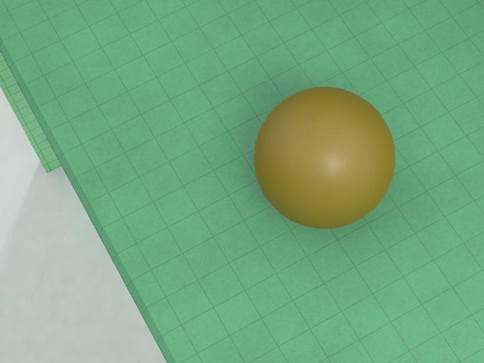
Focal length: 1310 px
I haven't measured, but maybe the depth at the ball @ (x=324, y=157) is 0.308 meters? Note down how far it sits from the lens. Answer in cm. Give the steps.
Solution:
Real size ≈ 3.9 cm
Edges: (253, 157), (395, 157)
Size in pixels = 395 - 253 = 142 px
Distance = focal length * real size / size in pixels = 1310 * 3.9 / 142 = 36.0 cm
